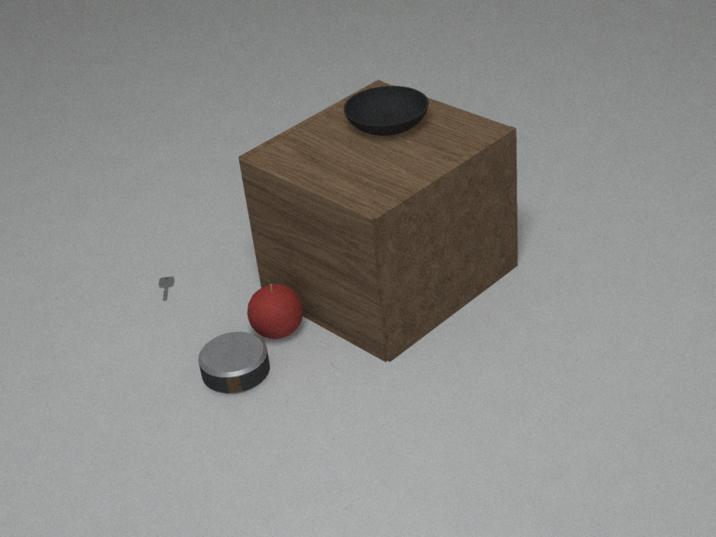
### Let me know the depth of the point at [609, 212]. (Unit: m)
1.63m

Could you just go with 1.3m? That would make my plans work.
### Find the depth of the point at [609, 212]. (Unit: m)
1.63m

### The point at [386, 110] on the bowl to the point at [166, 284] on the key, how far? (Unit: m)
0.39m

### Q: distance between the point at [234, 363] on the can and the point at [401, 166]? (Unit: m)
0.31m

